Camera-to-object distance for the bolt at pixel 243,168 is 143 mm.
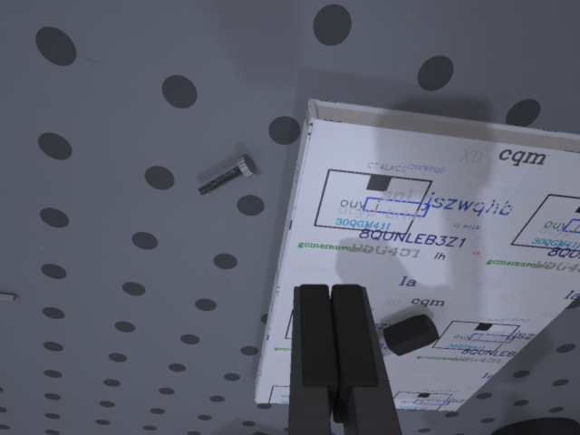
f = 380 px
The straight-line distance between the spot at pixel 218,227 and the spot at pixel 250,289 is 48 mm.
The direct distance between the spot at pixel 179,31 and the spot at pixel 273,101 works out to 37 mm.
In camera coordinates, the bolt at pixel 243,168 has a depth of 143 mm.
